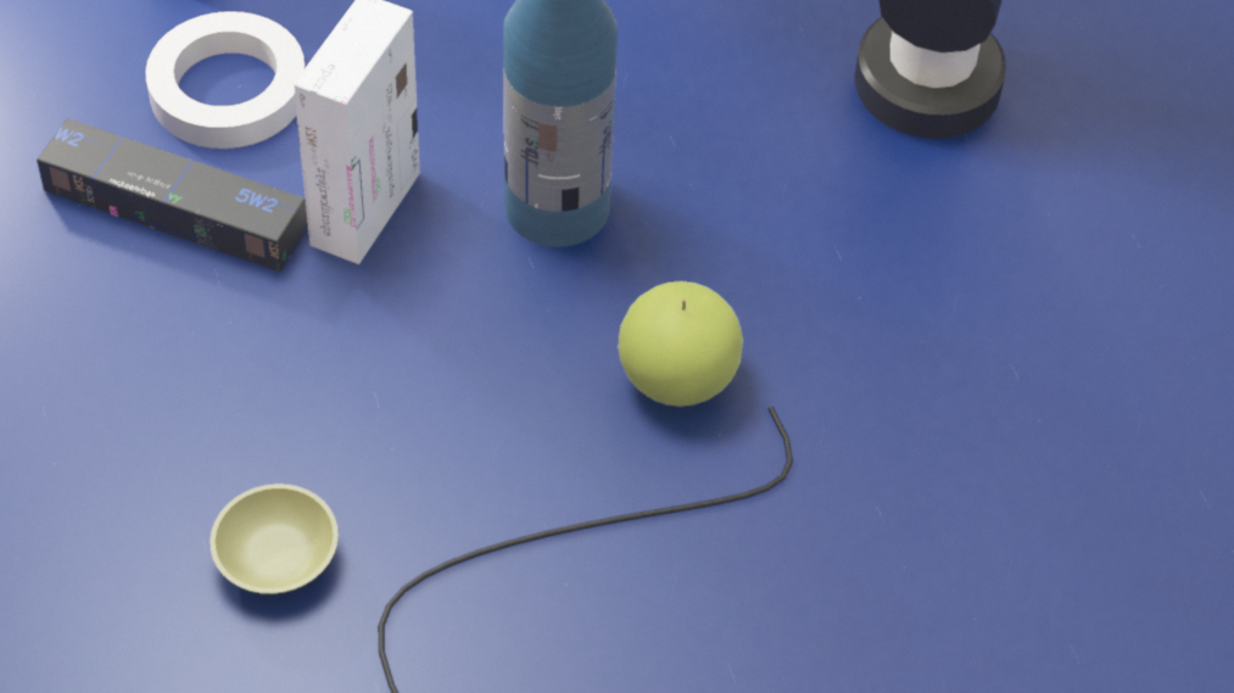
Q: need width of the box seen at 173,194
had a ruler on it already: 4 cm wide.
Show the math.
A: Real span ≈ 4.0 cm (your figure)
Answer: 4.0 cm
